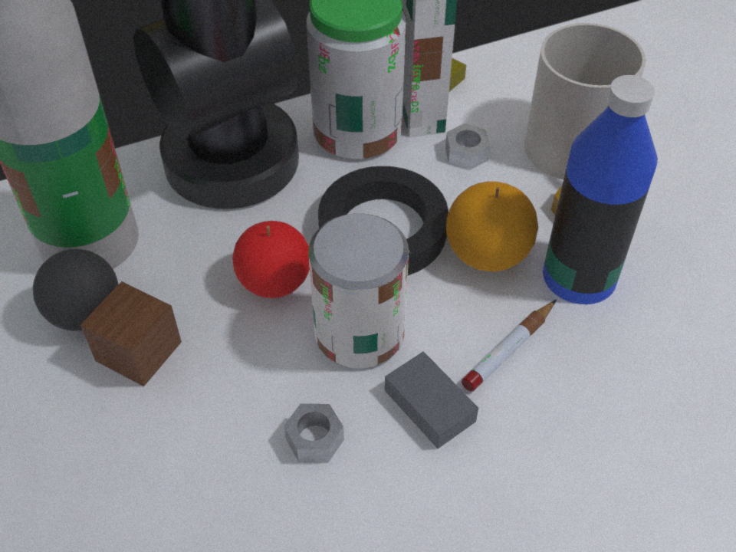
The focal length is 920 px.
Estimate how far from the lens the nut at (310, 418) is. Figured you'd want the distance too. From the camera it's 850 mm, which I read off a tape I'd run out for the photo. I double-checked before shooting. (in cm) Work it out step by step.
Depth = 85.0 cm (given)
No estimate is needed, so the answer is 85.0 cm.
